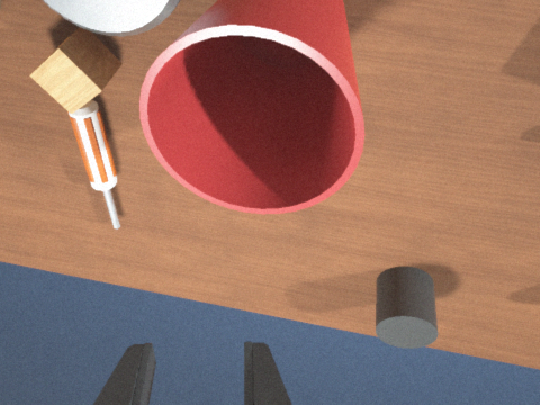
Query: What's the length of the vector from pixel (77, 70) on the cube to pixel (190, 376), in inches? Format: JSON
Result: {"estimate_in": 107.6}
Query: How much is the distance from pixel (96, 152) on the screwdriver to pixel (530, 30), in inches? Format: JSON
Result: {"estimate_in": 9.8}
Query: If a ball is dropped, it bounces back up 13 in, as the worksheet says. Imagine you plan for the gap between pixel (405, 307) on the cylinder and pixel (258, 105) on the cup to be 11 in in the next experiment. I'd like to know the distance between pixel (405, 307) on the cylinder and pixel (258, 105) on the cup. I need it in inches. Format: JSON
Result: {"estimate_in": 7.2}
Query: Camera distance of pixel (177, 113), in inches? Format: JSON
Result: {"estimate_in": 7.9}
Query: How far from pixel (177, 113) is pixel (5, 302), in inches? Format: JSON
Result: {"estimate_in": 107.9}
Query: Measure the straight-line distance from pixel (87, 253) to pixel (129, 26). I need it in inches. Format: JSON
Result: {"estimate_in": 10.1}
